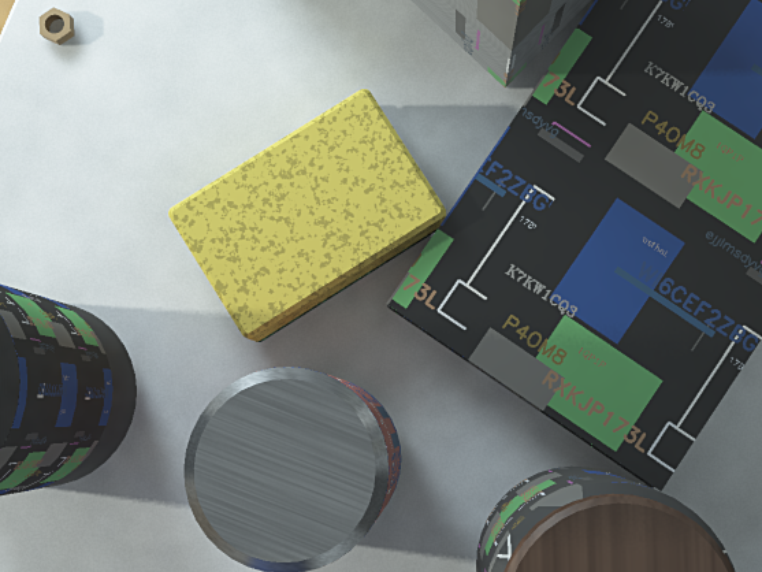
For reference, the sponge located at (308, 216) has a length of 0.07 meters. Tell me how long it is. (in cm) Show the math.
Actual size ≈ 7.0 cm (as stated)
So the length is 7.0 cm.
